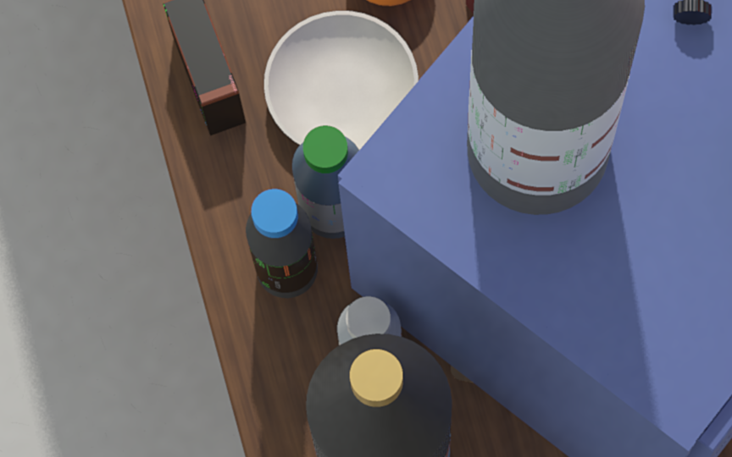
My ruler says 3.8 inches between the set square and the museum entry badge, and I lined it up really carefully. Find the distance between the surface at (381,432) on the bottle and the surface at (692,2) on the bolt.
13 inches
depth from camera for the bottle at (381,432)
50.7 inches
